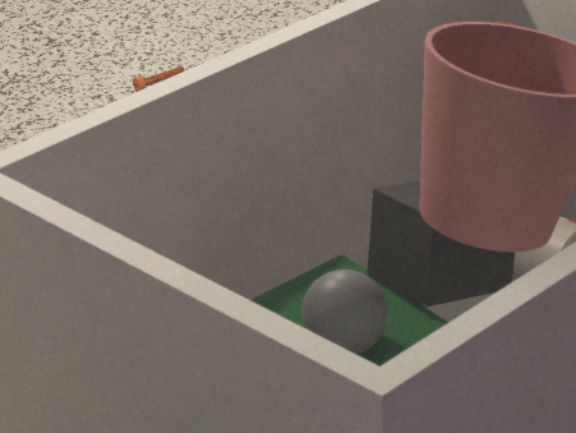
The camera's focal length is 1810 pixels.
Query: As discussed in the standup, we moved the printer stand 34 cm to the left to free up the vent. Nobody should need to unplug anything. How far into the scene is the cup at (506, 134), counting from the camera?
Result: Maybe 78.6 cm.
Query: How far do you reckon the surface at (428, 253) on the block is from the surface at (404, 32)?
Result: ~18.2 cm
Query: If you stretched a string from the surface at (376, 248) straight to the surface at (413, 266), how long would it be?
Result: It comes to 3 cm.
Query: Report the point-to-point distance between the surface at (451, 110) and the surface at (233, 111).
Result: Roughly 15.5 cm in a straight line.
